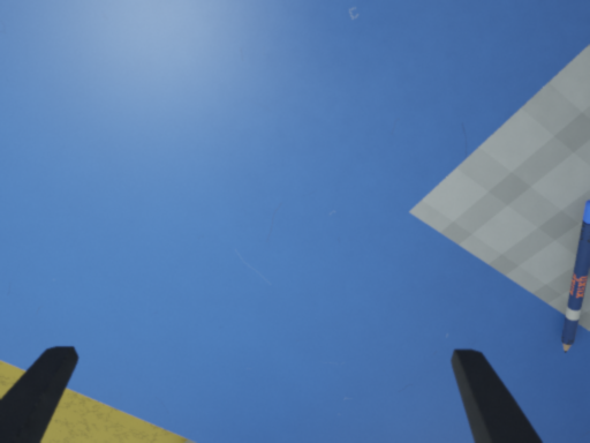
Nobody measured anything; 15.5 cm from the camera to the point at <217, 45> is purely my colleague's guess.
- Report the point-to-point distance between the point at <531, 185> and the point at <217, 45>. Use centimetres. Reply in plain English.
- ~17.1 cm
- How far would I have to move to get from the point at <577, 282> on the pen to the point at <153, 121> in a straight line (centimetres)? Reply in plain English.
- Estimated: 25.3 cm.
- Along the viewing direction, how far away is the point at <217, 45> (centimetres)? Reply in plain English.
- About 19.3 cm.
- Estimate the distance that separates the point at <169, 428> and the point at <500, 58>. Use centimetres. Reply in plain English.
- 39.7 cm
